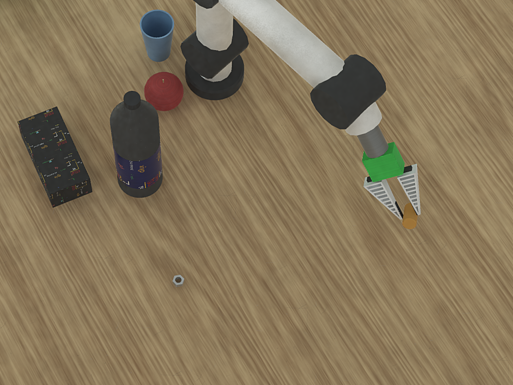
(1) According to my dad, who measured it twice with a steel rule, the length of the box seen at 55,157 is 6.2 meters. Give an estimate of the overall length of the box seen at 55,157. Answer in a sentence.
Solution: That 6.2 meters doesn't fit this picture. I'd estimate 0.18 meters.
